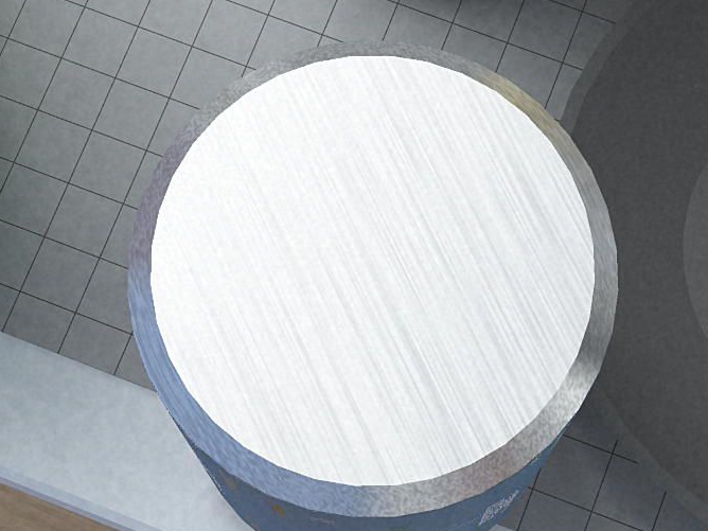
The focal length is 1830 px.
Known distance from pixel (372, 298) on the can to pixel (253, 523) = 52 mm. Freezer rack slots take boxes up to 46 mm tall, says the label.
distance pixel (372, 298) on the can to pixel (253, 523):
52 mm
